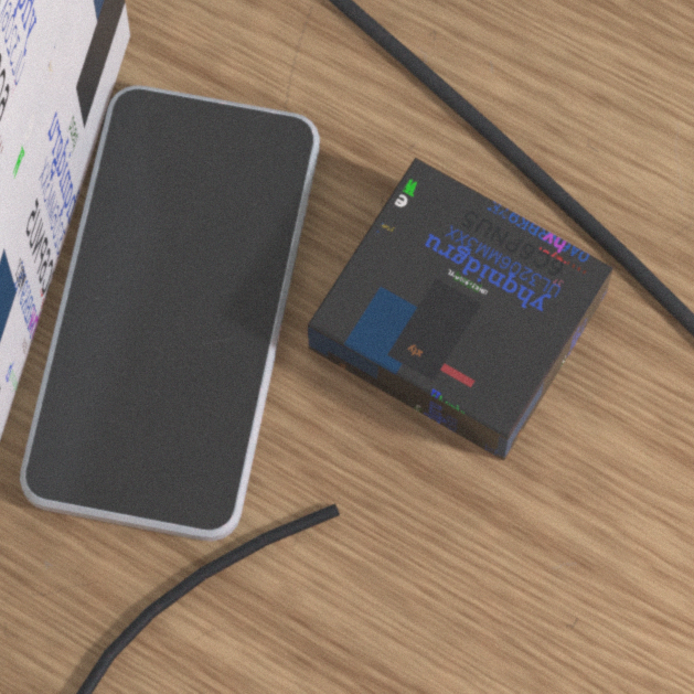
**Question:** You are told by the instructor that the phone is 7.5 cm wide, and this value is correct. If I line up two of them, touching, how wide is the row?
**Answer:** It works out to 15 cm.

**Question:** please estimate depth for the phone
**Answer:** The phone has a depth from the camera of 102.6 cm.

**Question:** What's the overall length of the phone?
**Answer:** The overall length of the phone works out to 15.4 cm.

